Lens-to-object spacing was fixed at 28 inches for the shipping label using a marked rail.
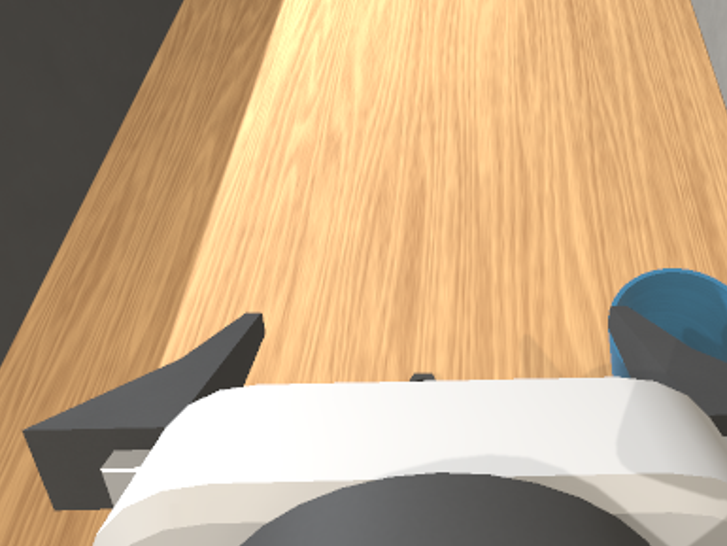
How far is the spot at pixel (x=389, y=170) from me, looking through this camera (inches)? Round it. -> 23
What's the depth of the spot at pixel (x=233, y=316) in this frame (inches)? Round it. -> 21
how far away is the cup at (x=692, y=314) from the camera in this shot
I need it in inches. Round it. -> 13
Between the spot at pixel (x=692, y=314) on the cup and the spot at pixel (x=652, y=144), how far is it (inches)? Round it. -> 9
